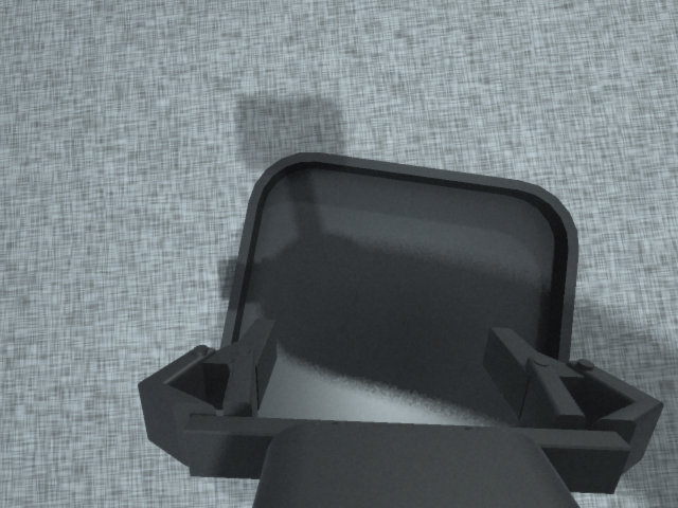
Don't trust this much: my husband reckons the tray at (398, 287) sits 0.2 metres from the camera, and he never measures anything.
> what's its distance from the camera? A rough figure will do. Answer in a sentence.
The tray at (398, 287) sits 0.21 metres from the camera.
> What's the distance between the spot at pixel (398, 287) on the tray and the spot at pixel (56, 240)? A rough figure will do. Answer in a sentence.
The distance from the spot at pixel (398, 287) on the tray to the spot at pixel (56, 240) is 0.25 metres.
